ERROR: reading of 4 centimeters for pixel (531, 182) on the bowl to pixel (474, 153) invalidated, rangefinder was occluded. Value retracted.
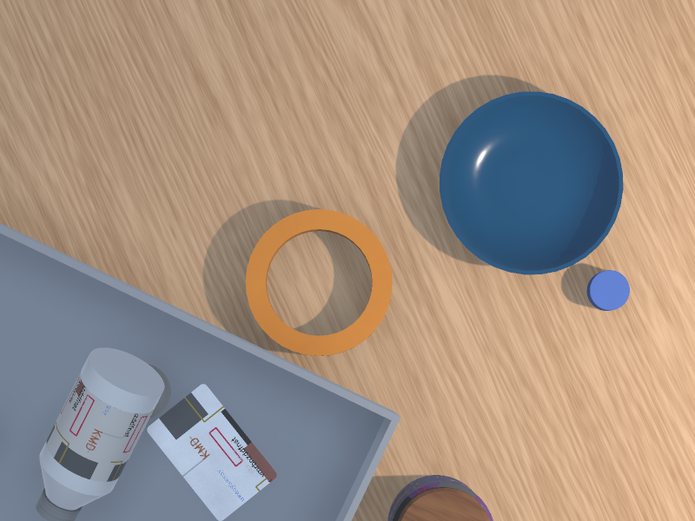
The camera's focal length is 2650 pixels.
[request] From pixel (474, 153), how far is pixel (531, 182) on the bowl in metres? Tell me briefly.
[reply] I'd say 0.05 m.
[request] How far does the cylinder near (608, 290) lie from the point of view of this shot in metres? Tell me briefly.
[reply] 1.89 m from the camera.
